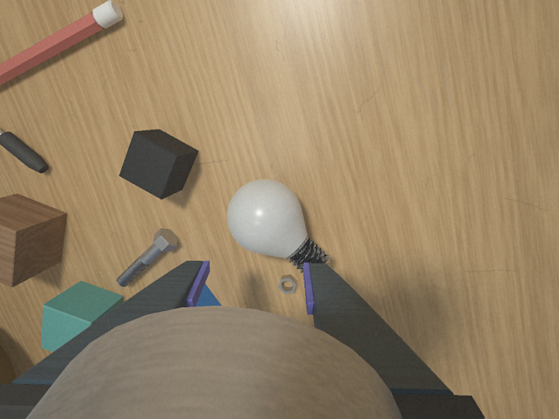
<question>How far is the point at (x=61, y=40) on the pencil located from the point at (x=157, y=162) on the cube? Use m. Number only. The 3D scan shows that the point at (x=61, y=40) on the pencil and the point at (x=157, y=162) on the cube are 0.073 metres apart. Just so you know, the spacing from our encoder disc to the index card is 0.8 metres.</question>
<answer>0.073</answer>
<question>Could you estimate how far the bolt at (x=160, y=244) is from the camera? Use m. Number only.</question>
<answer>0.169</answer>
